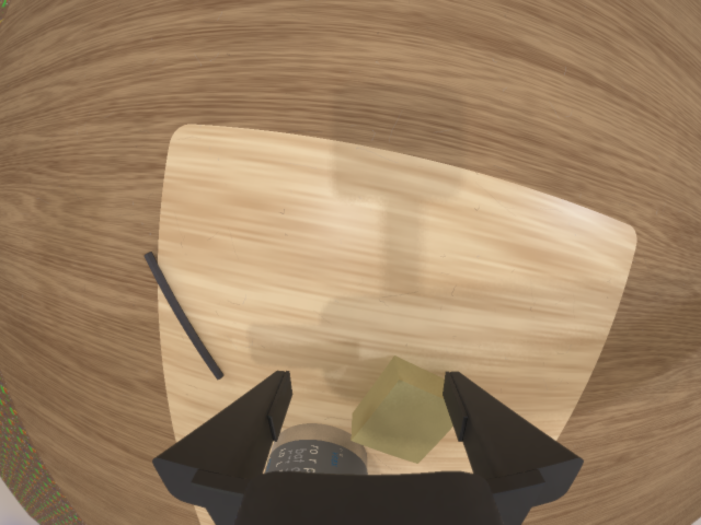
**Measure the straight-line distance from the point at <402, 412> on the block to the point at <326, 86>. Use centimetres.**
16.7

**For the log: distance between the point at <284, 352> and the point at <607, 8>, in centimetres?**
30.6

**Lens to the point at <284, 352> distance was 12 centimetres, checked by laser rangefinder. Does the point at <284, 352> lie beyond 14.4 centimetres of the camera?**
No

